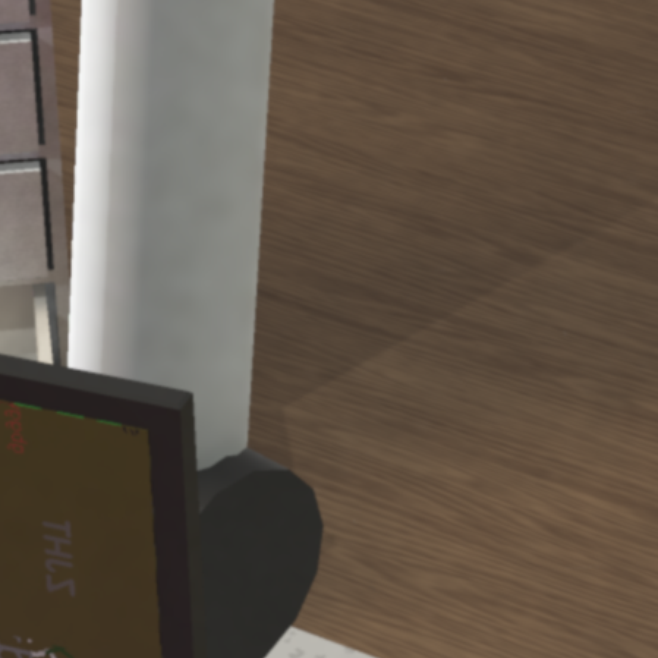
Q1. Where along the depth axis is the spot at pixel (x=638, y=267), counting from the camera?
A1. 3.328 meters, roughly.

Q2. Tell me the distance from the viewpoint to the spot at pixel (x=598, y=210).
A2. Roughly 3.403 meters from the viewpoint.

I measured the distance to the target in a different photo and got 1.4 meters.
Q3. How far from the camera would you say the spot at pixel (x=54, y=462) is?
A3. 1.09 meters, roughly.

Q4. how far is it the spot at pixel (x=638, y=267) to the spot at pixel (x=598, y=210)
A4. That's roughly 0.092 meters.

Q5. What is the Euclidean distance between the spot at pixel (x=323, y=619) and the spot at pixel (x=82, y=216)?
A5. It's about 1.493 meters.

